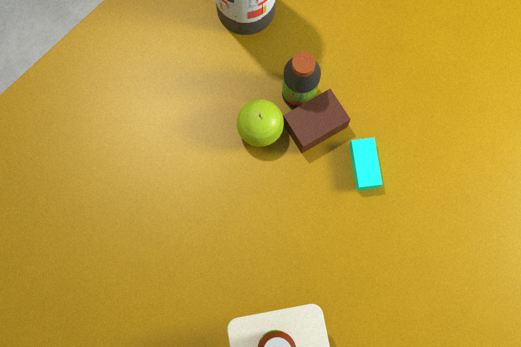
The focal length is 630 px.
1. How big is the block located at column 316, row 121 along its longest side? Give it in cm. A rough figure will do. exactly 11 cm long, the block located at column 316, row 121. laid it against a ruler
11 cm
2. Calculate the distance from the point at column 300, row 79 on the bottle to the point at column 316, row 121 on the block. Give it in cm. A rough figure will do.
~10 cm
